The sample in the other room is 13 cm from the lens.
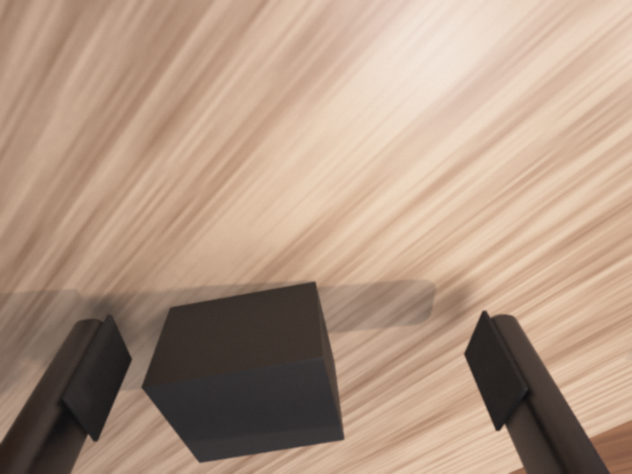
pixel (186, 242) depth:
10 cm
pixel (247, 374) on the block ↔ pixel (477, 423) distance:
13 cm
